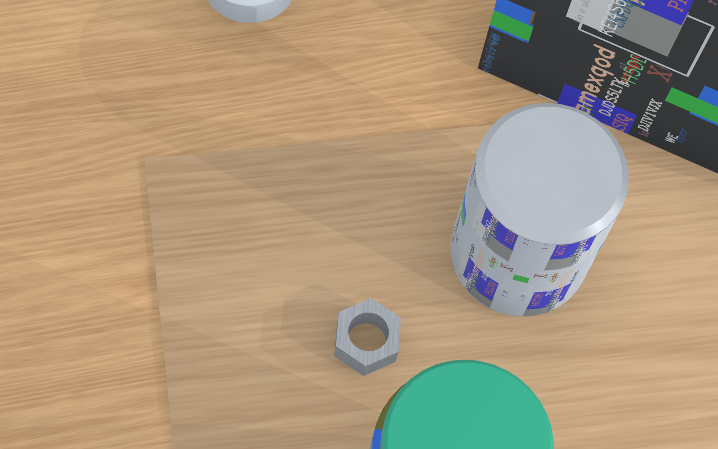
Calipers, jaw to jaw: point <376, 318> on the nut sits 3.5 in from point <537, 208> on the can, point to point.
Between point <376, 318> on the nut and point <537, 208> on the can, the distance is 3.5 in.
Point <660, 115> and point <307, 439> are 7.3 in apart.
